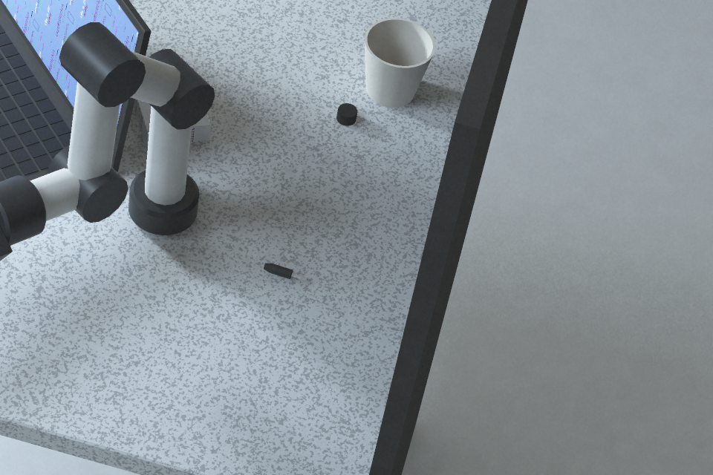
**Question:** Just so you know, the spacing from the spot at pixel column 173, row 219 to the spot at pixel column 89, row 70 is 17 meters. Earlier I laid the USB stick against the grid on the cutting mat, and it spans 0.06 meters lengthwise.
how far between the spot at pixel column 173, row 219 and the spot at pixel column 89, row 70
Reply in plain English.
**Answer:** About 0.28 meters, going by the photo. Is 17 meters a typo?

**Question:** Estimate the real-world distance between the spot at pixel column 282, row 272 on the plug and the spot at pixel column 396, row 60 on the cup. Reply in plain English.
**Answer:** Around 0.35 meters.

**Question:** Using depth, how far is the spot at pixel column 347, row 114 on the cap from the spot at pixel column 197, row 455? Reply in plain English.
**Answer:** About 0.49 meters.

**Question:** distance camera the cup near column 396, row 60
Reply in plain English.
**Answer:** Roughly 2.36 meters.

